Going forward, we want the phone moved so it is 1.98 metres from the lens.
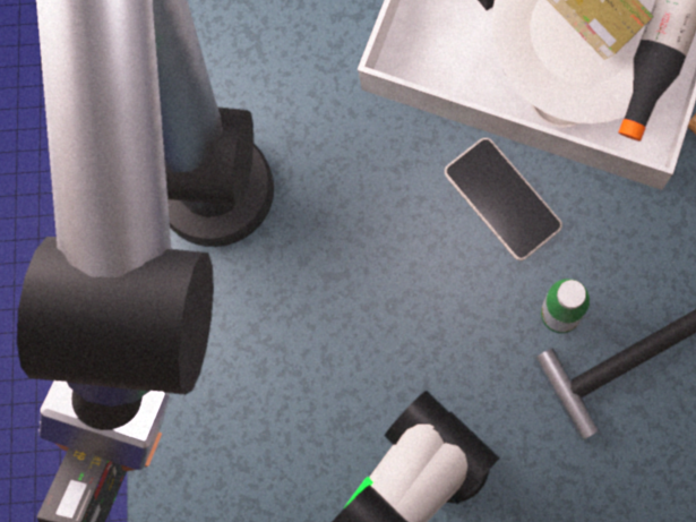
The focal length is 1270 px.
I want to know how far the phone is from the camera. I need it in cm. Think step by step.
Physical size ≈ 7.1 cm
Endpoints: (481, 217), (524, 180)
Apparent size = √((524 − 481)² + (217 − 180)²) = 57 px
Distance = focal length × physical size ÷ apparent size = 1270 × 7.1 ÷ 57 = 158.2 cm
